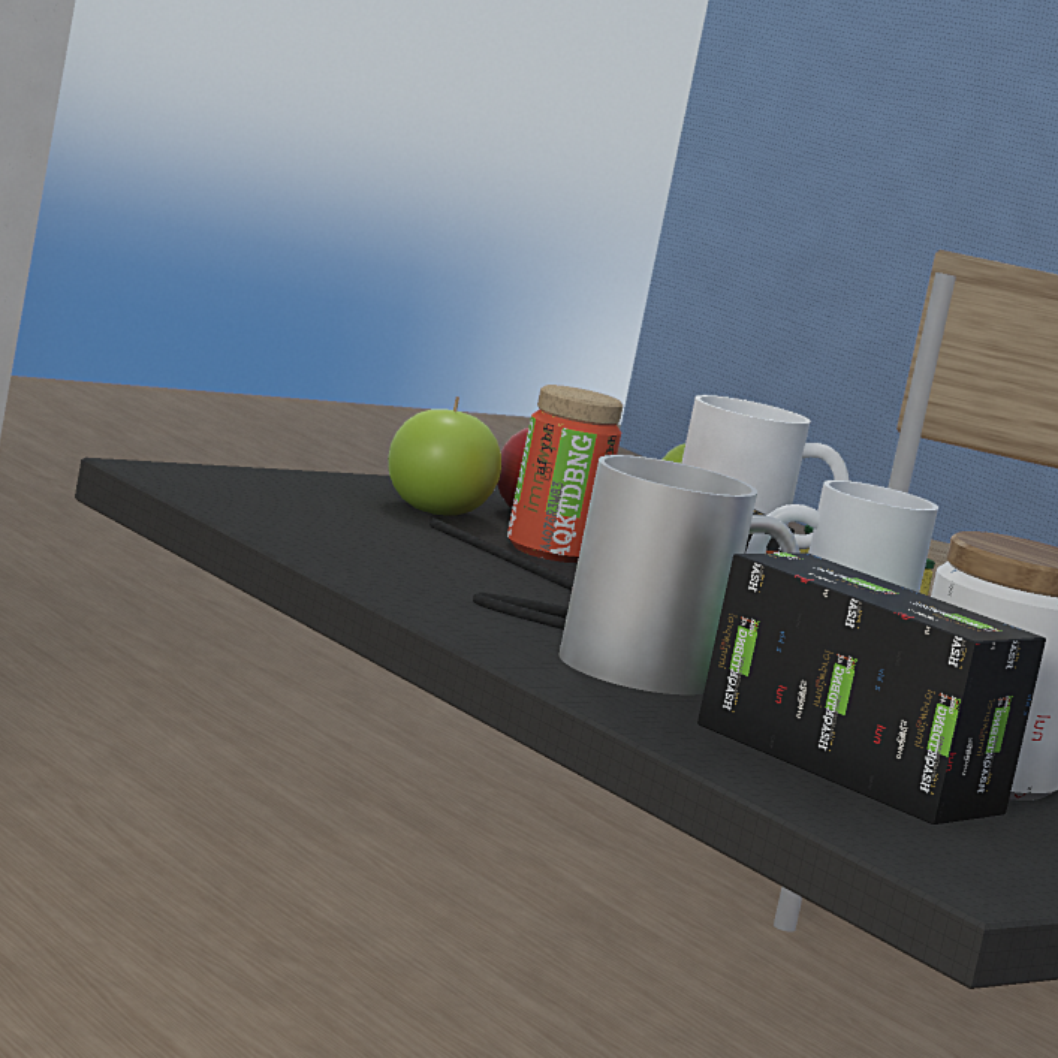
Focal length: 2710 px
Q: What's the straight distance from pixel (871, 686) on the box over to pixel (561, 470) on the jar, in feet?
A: 1.5 feet
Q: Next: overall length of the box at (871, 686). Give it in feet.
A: 0.5 feet
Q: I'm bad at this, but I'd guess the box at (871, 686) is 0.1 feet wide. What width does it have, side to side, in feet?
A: 0.3 feet
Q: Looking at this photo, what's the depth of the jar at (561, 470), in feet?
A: 5.7 feet
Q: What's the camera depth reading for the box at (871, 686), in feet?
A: 4.4 feet
